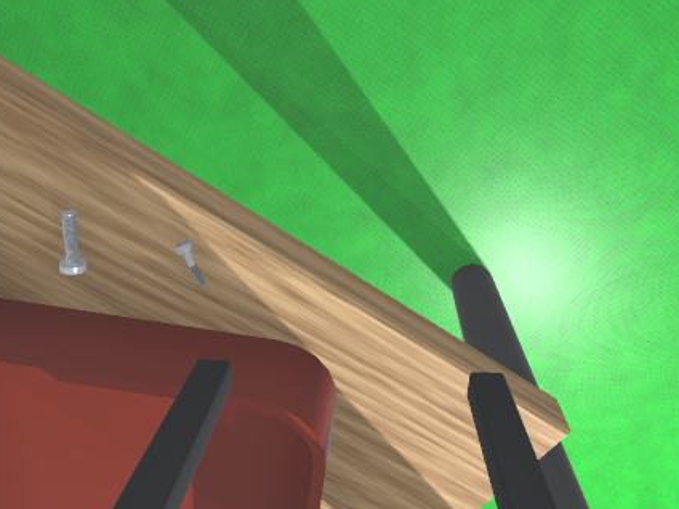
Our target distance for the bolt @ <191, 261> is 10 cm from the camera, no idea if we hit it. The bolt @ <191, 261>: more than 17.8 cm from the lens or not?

Yes

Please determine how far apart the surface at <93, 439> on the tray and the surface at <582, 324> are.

In the real scene, the surface at <93, 439> on the tray and the surface at <582, 324> are separated by 98.8 cm, point to point.

